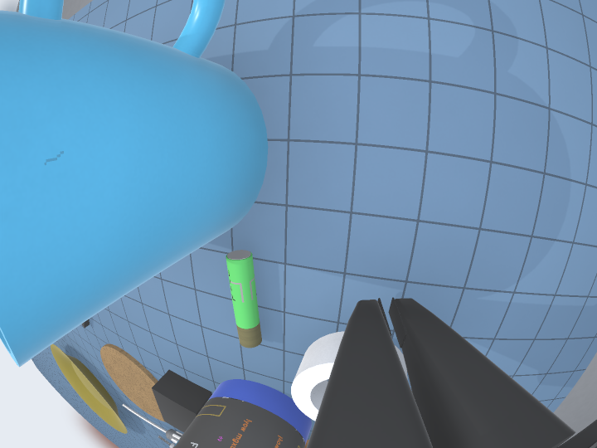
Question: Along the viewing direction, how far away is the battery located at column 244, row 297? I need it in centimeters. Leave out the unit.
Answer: 10.4

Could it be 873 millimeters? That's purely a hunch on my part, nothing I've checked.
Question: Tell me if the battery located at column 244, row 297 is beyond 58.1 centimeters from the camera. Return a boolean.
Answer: false

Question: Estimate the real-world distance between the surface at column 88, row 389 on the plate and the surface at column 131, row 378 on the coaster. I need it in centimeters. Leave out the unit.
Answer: 21.8

